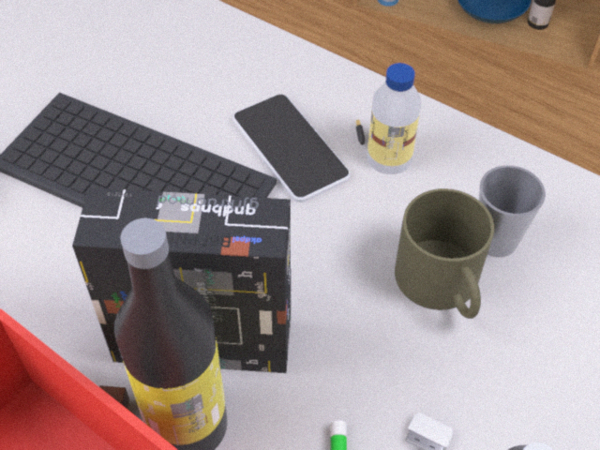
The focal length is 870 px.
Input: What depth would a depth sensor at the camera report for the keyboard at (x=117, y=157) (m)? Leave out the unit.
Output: 0.998
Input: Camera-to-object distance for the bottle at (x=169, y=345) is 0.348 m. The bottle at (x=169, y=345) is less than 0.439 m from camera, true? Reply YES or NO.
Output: YES
